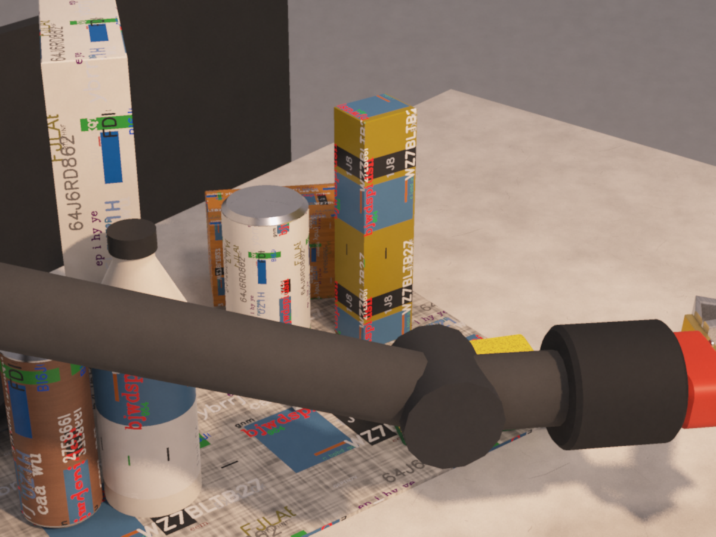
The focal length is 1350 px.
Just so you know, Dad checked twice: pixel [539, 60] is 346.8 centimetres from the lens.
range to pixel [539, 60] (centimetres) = 346.8
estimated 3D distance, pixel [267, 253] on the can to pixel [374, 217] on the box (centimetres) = 8.4
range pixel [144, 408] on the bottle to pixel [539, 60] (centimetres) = 276.8
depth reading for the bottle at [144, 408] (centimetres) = 83.8
